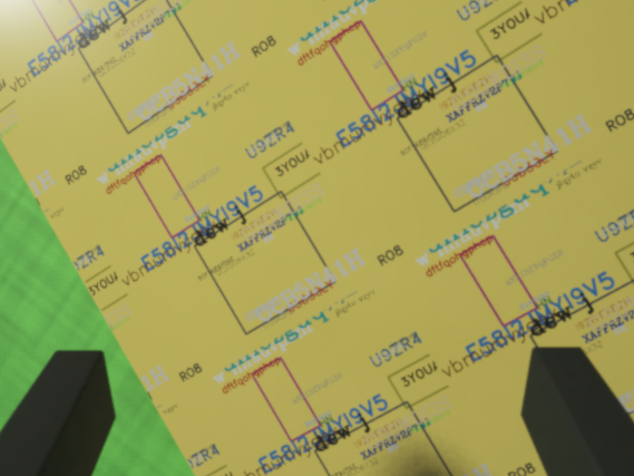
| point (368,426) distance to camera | 17.2 centimetres |
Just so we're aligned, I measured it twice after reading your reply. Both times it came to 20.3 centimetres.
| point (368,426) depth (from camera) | 20.3 centimetres |
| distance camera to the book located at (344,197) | 19.9 centimetres |
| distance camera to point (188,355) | 21.2 centimetres |
